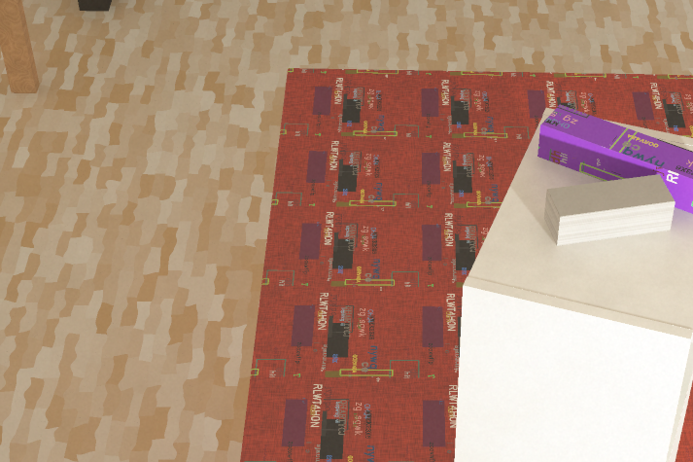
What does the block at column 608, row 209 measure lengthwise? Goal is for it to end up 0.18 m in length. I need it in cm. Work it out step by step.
Depth ~ 131.1 cm
Endpoints: (544, 218), (673, 200)
Span in pixels = sqrt((673 - 544)**2 + (218 - 200)**2) = 130 px
Focal length ~ 1380 px
True span = depth * span in pixels / focal length = 131.1 * 130 / 1380 = 12.3 cm
